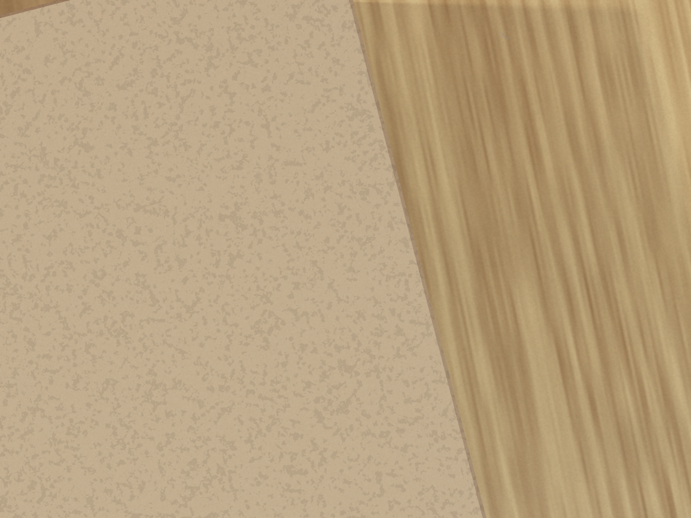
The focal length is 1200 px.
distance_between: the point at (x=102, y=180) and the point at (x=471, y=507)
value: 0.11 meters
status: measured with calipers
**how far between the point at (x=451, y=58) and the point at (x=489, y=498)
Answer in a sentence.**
The Euclidean distance from the point at (x=451, y=58) to the point at (x=489, y=498) measures 0.127 meters.

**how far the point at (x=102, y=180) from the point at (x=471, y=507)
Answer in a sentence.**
The direct distance between the point at (x=102, y=180) and the point at (x=471, y=507) works out to 0.11 meters.

